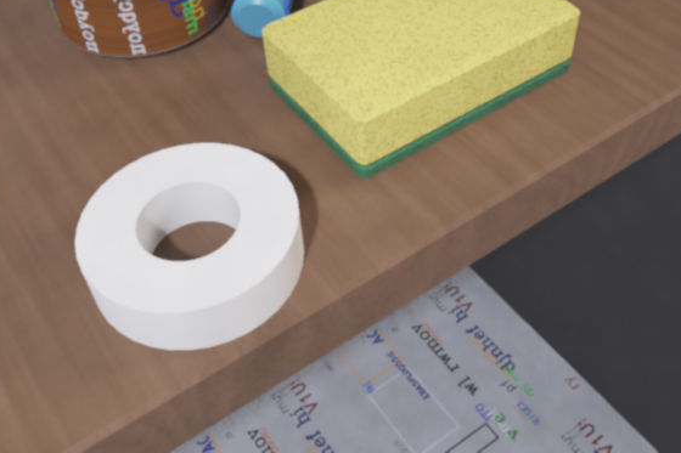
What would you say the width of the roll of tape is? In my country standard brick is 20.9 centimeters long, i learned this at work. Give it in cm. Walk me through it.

Depth ≈ 23.8 cm
Edge pixels: (87, 281), (298, 211)
Apparent size = √((298 − 87)² + (281 − 211)²) = 222 px
Focal length ≈ 810 px
Actual size = depth × apparent size ÷ focal length = 23.8 × 222 ÷ 810 = 6.5 cm
